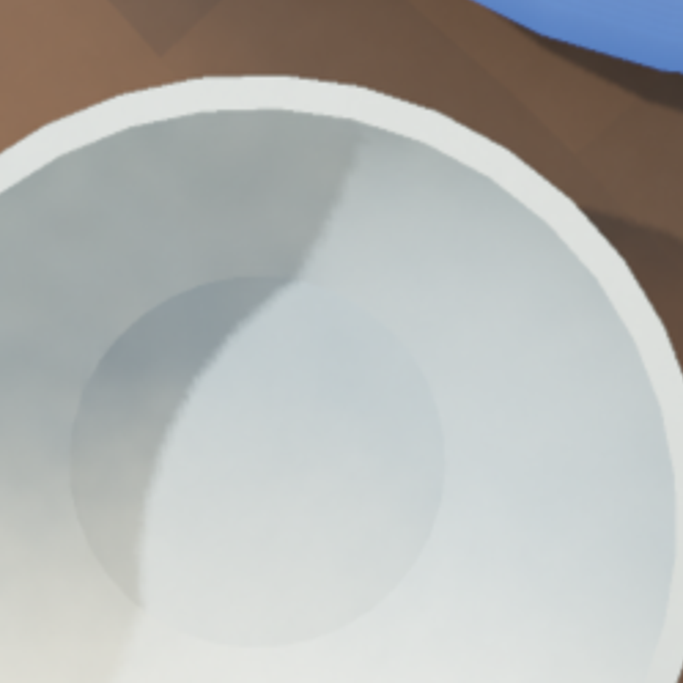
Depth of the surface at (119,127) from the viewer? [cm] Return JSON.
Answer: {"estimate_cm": 10.9}
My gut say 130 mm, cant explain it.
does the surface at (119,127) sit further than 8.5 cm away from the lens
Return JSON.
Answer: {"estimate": true}
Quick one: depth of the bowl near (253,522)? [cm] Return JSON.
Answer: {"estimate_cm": 14.4}
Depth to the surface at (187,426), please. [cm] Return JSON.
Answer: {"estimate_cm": 14.2}
